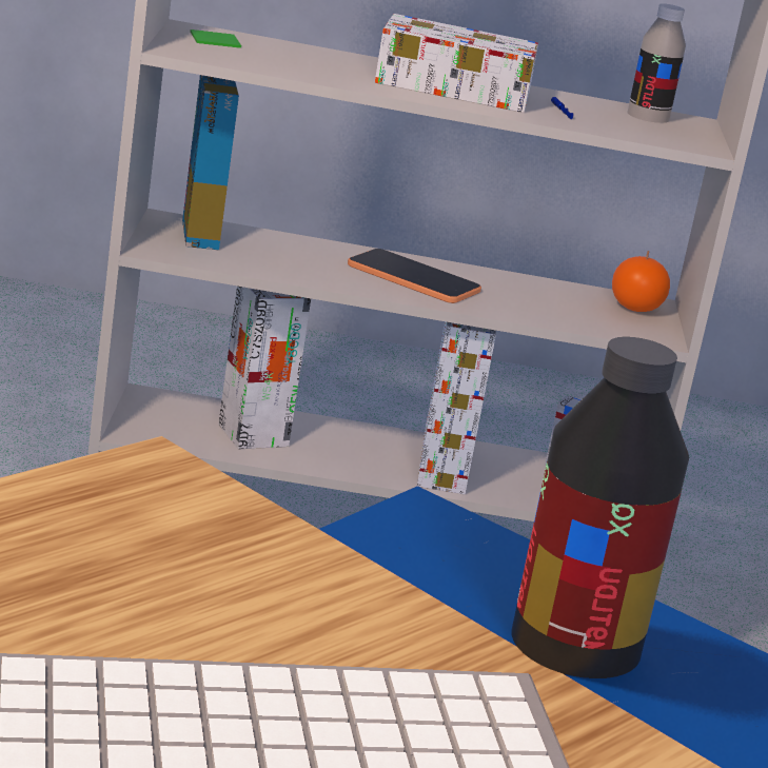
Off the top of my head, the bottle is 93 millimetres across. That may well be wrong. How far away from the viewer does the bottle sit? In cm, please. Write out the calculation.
Actual size ≈ 5.8 cm
Edge pixels: (541, 491), (673, 522)
Size in pixels = √((673 - 541)² + (522 - 491)²) = 136 px
Focal length ≈ 1880 px
Distance from the camera = focal length · actual size / size in pixels = 1880 · 5.8 / 136 = 80.2 cm
